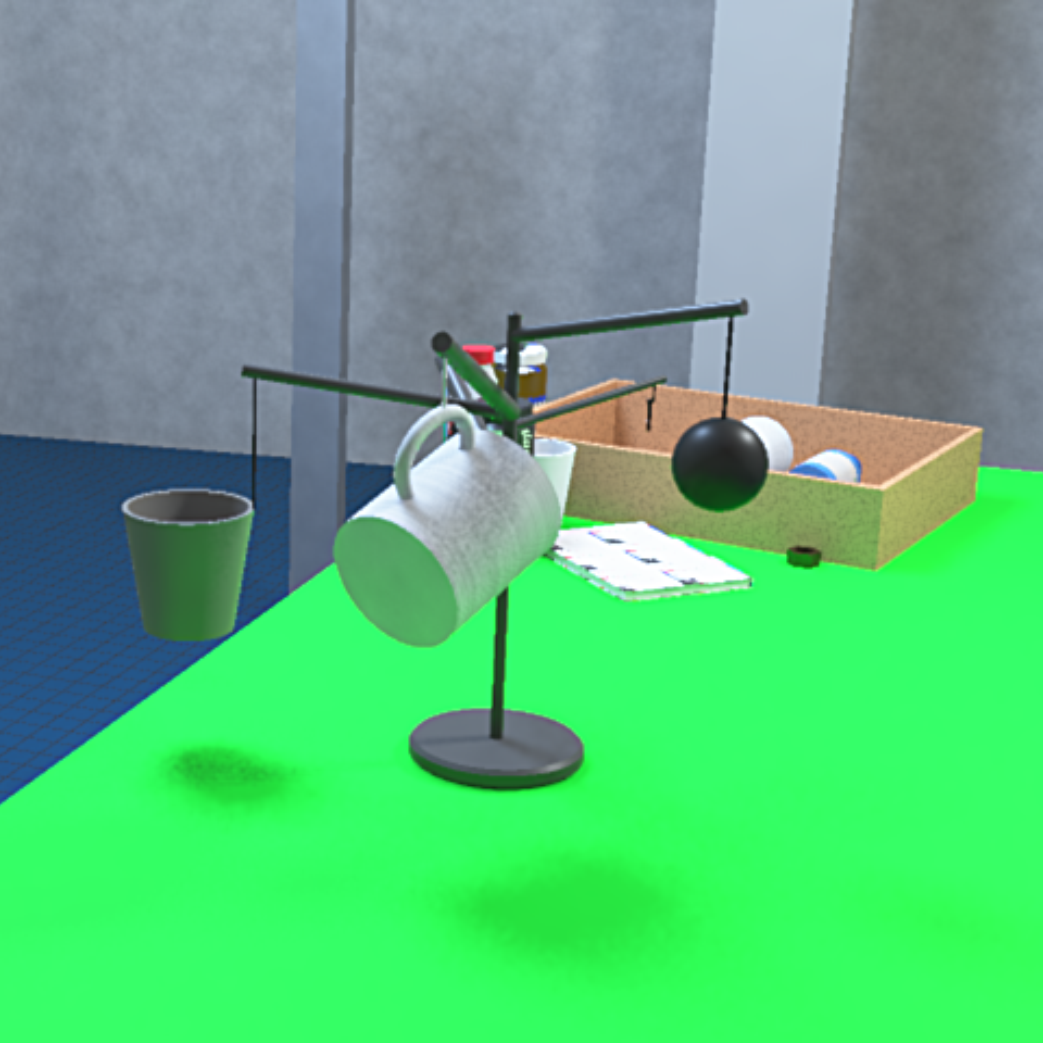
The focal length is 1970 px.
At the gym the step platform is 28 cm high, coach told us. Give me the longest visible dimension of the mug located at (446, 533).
~13.6 cm
